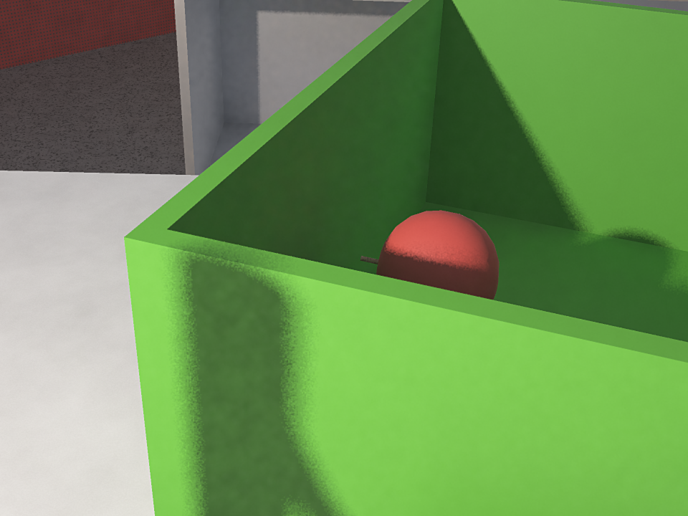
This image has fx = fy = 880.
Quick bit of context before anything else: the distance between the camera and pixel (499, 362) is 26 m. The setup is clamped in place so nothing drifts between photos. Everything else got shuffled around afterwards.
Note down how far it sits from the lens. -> 26 m can't be right. It looks like about 26.5 cm.
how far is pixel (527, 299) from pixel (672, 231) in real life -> Straight line: 13.9 cm.
